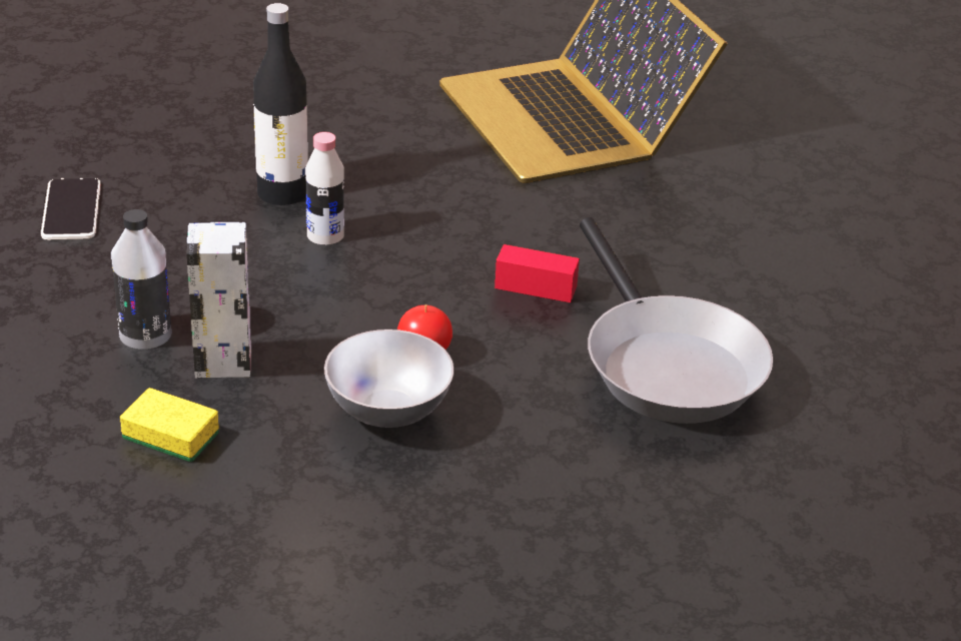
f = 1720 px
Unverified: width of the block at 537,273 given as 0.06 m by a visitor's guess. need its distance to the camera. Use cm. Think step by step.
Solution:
Actual size: about 6.0 cm
Edge pixels: (532, 294), (540, 252)
Size in pixels = sqrt((540 - 532)^2 + (294 - 252)^2) = 43 px
Distance = focal length * actual size / size in pixels = 1720 * 6.0 / 43 = 240.0 cm
